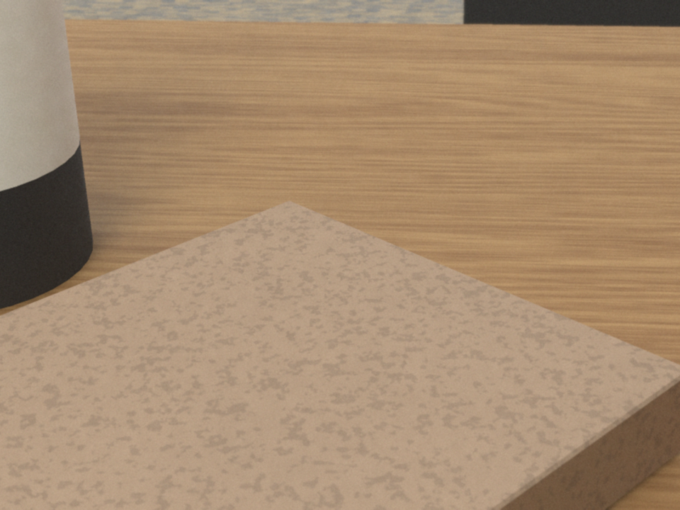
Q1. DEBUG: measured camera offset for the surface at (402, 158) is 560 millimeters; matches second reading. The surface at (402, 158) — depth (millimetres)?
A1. 560 millimeters.

